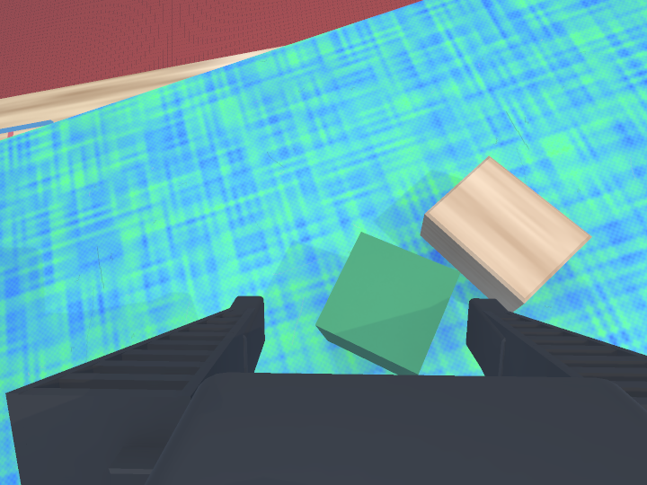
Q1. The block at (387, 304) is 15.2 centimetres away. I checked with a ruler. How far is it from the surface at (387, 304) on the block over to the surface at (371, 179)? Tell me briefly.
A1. I get 7.6 centimetres.

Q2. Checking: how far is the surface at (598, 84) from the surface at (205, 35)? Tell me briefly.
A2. It comes to 140.4 centimetres.

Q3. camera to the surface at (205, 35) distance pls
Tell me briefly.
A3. 140.2 centimetres from the camera.

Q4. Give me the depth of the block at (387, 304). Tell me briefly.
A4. The camera is 15.2 centimetres from the block at (387, 304).

